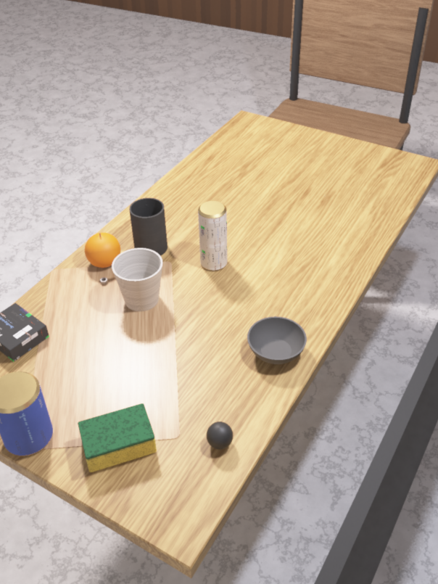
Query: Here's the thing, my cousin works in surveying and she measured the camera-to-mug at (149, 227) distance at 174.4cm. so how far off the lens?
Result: 174.4cm.
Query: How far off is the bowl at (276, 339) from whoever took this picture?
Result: 157.4cm.
